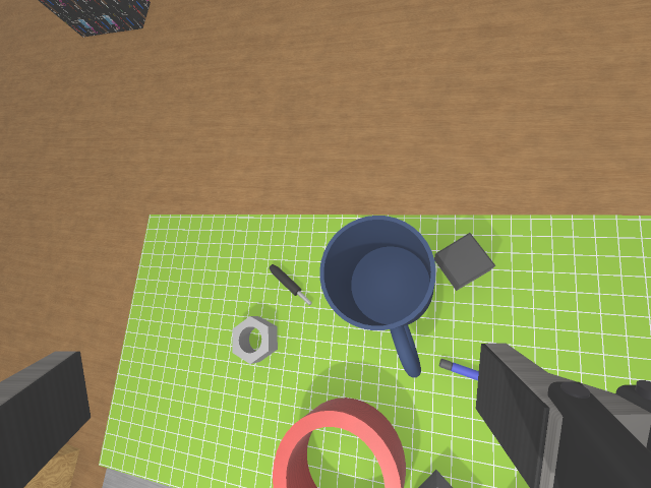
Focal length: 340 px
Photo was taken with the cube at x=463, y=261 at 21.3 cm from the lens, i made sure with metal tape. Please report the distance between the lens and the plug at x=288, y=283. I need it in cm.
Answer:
26.4 cm.
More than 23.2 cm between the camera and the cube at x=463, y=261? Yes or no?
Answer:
no
